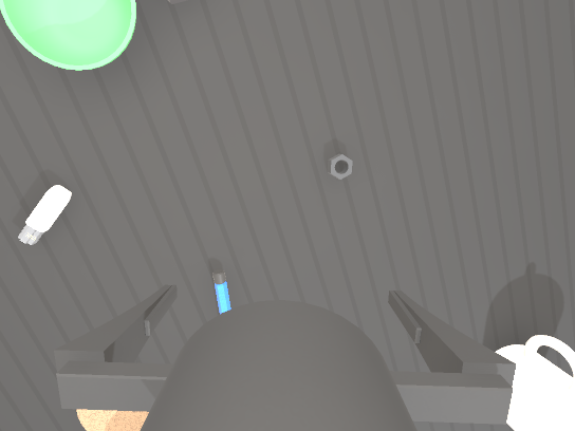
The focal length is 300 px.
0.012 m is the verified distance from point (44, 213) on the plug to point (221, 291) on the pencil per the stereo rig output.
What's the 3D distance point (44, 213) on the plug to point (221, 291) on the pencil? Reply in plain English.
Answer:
0.012 m can't be right. It looks like about 0.156 m.
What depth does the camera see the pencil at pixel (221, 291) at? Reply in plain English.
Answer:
Maybe 0.272 m.
